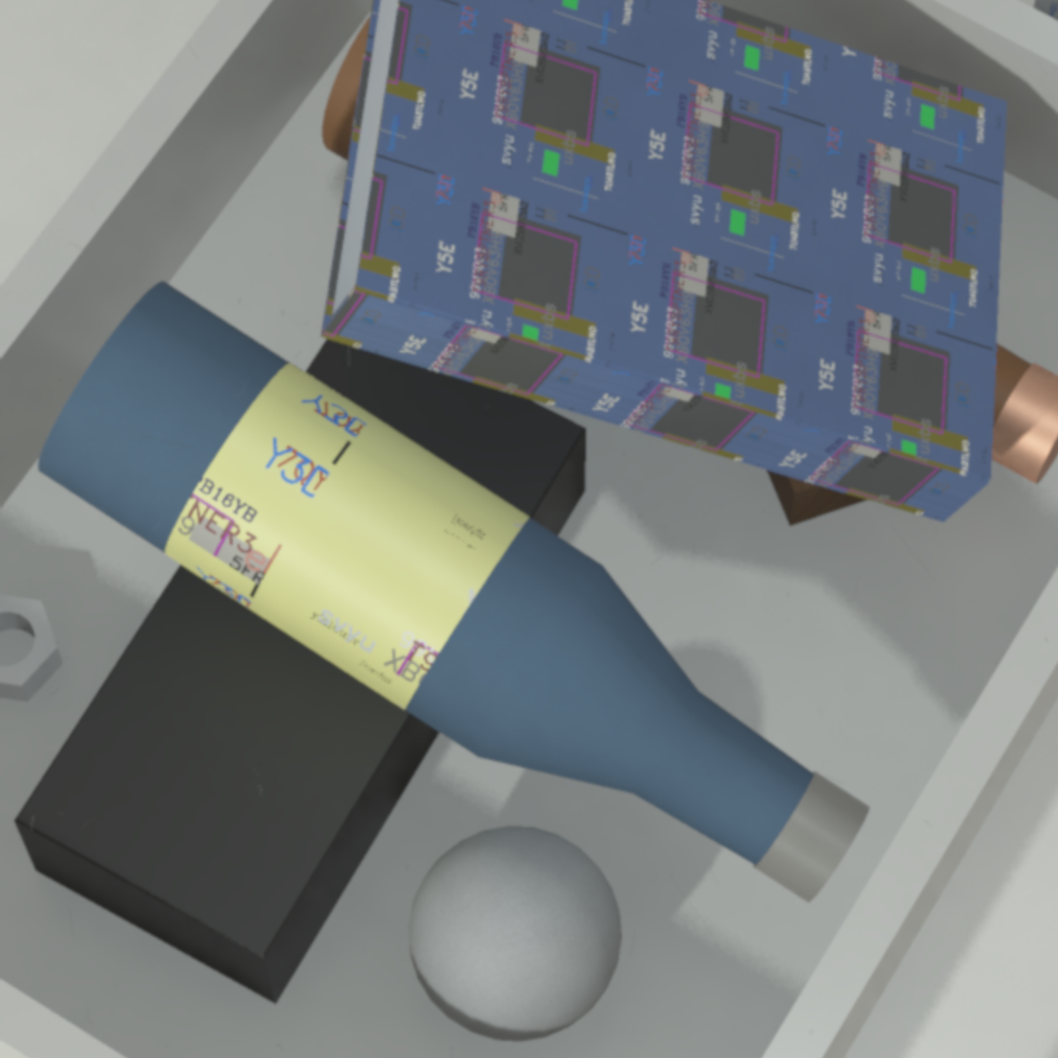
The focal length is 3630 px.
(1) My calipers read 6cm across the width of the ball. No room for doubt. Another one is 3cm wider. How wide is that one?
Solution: That comes to 9cm.
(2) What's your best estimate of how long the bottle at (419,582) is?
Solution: It's 25cm long.
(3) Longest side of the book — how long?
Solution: 19.9cm end to end.
